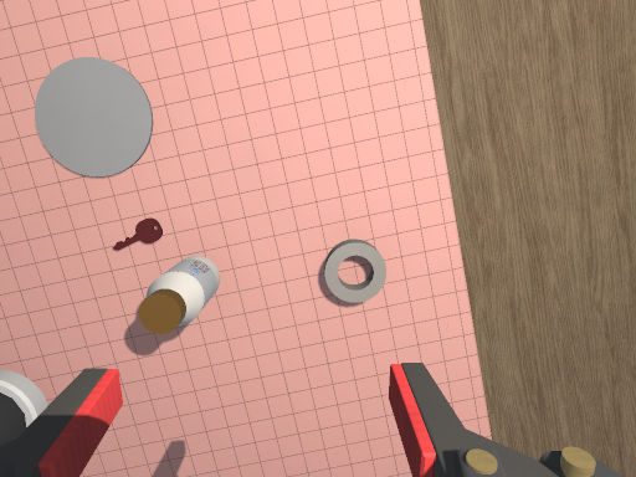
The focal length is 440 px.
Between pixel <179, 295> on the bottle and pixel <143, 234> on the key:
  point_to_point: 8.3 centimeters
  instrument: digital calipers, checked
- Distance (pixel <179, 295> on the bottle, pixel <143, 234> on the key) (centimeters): 8.3
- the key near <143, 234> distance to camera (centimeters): 31
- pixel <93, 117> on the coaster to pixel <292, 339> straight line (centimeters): 20.9
